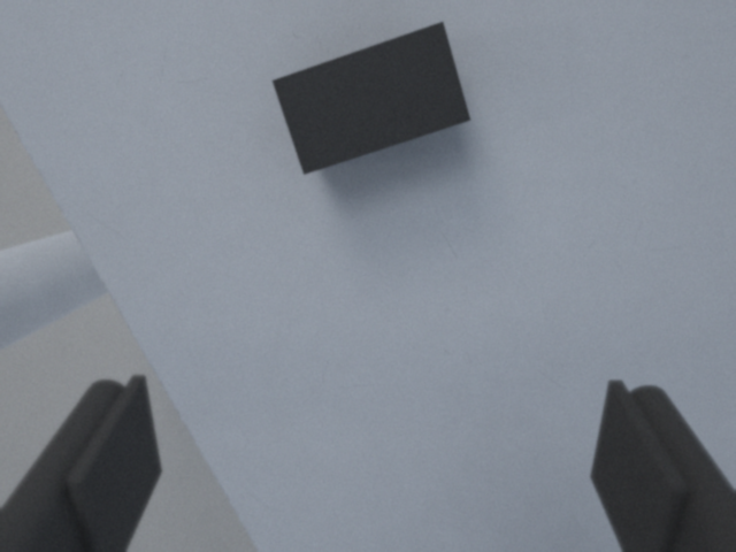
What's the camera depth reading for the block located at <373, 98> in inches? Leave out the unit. 11.4
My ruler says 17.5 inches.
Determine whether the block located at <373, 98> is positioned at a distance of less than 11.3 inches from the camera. Nope
